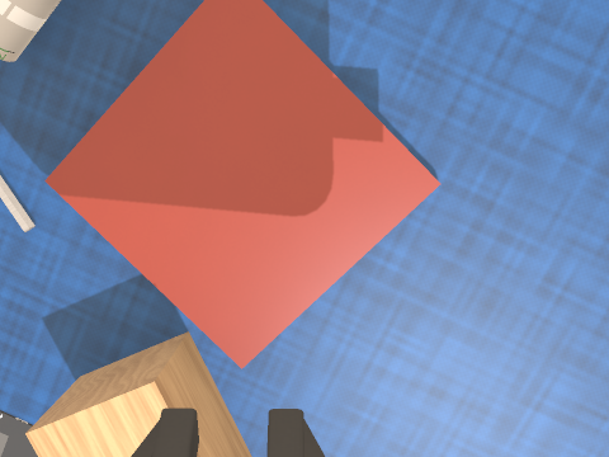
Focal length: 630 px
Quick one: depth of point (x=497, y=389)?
208 millimeters
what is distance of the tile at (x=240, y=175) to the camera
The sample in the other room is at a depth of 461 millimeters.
193 millimeters
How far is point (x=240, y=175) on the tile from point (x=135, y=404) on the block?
74 millimeters
